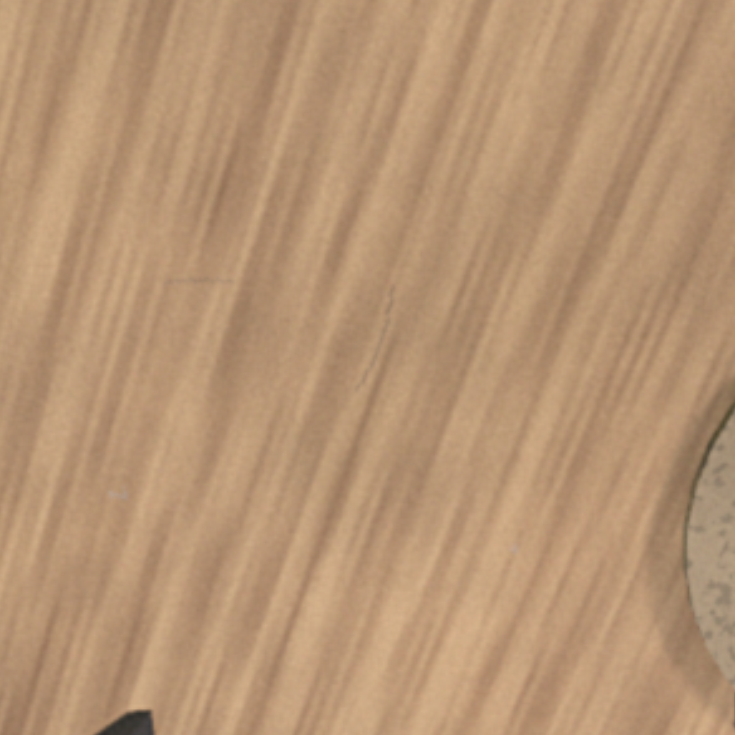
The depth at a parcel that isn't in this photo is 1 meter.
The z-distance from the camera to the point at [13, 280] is 0.21 meters.
